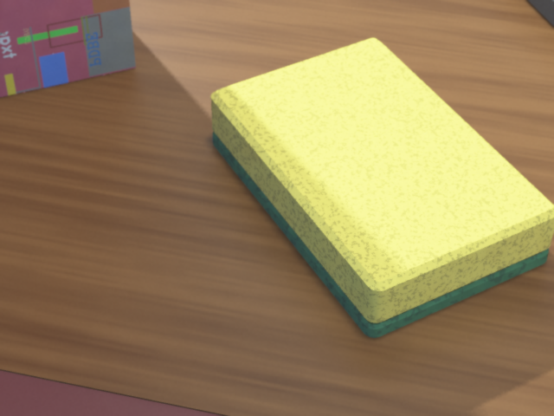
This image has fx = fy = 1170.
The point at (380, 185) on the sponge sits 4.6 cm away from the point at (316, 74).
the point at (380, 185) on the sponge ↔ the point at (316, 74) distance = 4.6 cm
